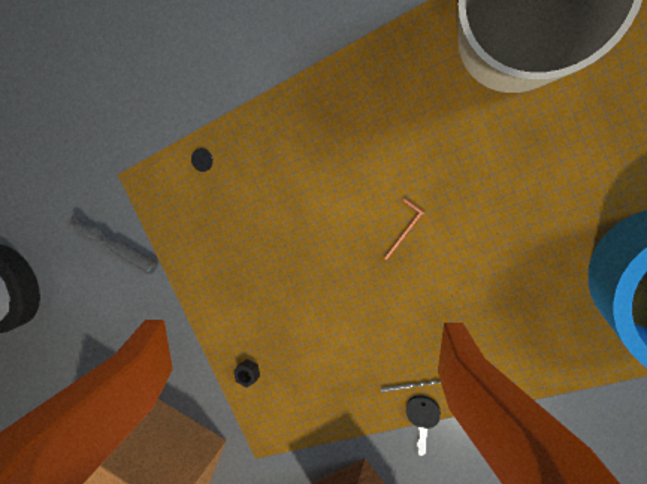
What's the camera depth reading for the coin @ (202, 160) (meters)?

I'd estimate 0.34 meters.

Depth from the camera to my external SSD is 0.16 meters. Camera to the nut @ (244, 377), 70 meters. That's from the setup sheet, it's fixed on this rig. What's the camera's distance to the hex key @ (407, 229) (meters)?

Roughly 0.3 meters.

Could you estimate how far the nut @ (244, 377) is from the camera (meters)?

Roughly 0.38 meters. The 70 meters figure must have the wrong number or unit.

